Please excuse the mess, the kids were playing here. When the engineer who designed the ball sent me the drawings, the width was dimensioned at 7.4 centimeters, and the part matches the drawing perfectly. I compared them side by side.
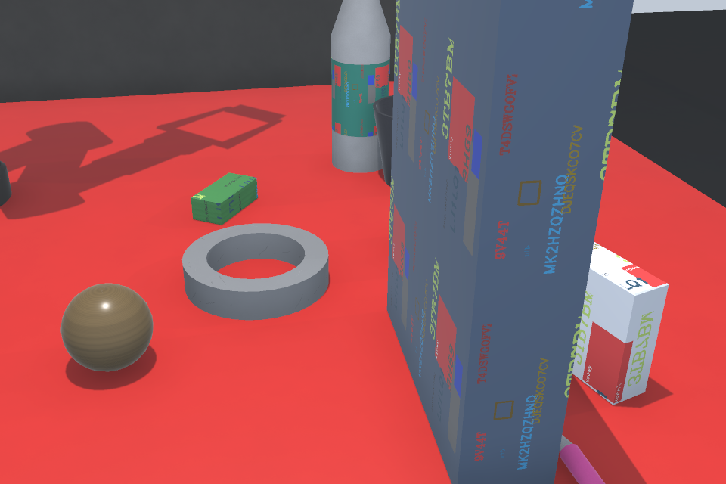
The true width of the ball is 7.4 centimeters.
